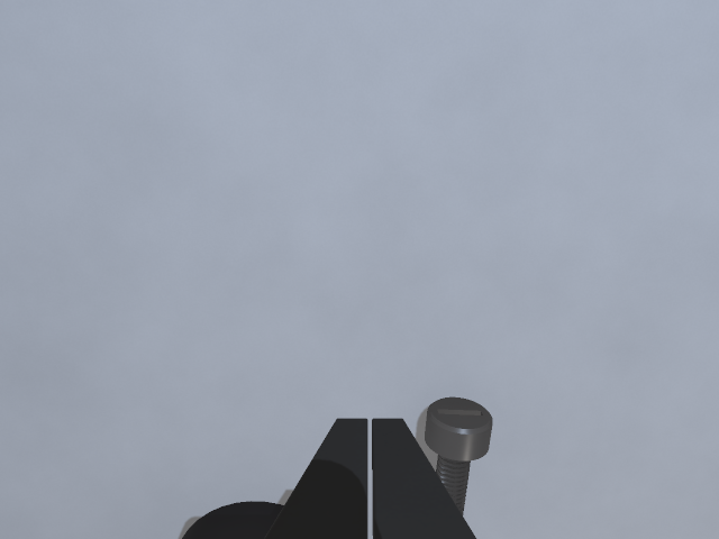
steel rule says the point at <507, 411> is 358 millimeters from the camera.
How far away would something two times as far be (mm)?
Going by the figure you gave, it's 716 millimeters.

